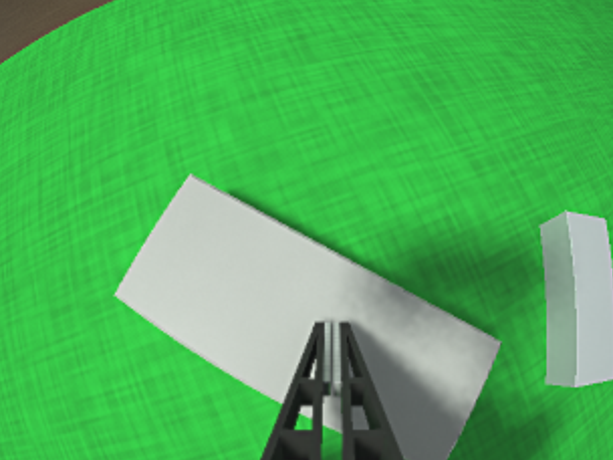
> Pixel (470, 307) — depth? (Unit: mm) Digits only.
134
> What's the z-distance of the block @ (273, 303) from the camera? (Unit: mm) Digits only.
106
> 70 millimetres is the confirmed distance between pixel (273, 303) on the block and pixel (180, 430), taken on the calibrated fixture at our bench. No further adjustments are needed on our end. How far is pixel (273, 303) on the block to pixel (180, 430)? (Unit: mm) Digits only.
70
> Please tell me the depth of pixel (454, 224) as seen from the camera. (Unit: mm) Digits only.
142
